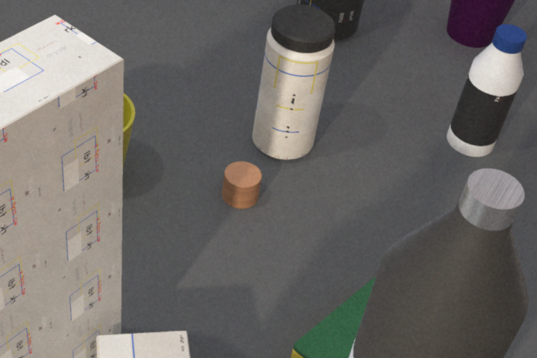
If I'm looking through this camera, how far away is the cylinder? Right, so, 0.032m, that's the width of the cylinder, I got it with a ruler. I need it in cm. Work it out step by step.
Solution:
Actual span = 3.2 cm (as stated)
Edges: (223, 182), (259, 187)
Span in pixels = sqrt((259 - 223)^2 + (187 - 182)^2) = 36 px
Focal length: about 920 px
Distance = focal length * actual span / span in pixels = 920 * 3.2 / 36 = 81.8 cm
